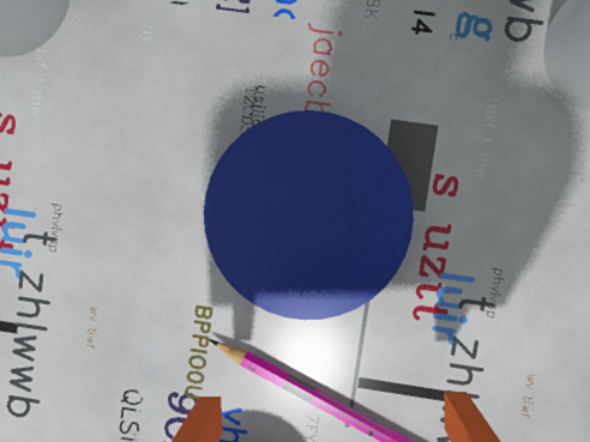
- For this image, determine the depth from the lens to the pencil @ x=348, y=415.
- 155mm
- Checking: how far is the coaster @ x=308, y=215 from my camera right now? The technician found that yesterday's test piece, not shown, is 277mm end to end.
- 154mm
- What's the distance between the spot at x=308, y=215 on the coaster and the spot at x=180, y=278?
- 63mm
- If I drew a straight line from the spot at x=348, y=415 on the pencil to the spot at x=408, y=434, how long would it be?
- 30mm
